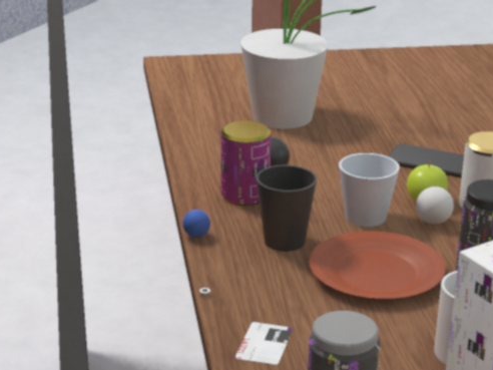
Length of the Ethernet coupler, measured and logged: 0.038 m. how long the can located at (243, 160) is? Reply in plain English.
The true length of the can located at (243, 160), not its pixel size, is 0.13 m.
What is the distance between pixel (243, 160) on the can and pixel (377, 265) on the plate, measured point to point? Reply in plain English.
Taking depth into account, pixel (243, 160) on the can and pixel (377, 265) on the plate are 0.27 m apart.
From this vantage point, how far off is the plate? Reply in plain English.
Measured from the camera, the plate is 1.7 m away.
